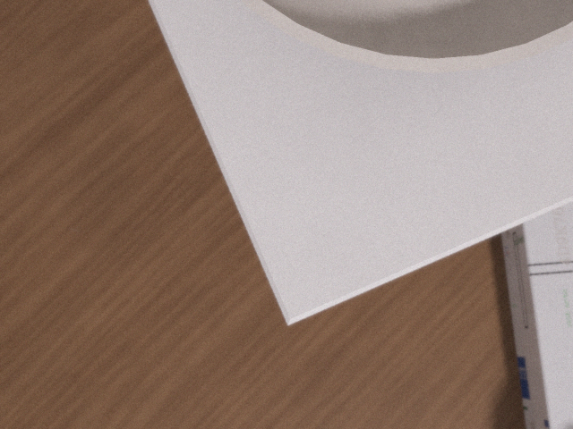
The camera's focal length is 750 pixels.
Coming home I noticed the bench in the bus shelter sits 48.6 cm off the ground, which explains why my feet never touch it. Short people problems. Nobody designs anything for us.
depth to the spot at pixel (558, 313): 37.1 cm.
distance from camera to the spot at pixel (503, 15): 16.7 cm.
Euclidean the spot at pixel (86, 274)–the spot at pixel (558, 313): 24.7 cm.
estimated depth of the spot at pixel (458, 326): 40.8 cm.
